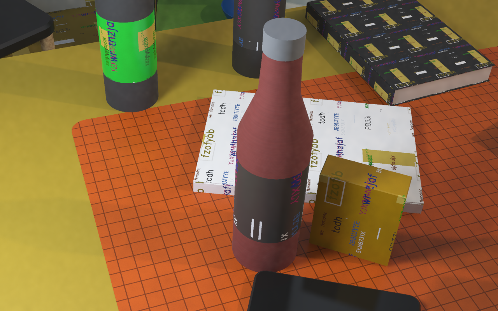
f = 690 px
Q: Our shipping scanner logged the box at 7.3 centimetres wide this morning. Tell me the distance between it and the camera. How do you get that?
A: Real size = 7.3 cm (given)
Opposite edges: (316, 198), (399, 221)
Apparent size = √((399 - 316)² + (221 - 198)²) = 86 px
Distance = focal length × real size / apparent size = 690 × 7.3 / 86 = 58.6 cm
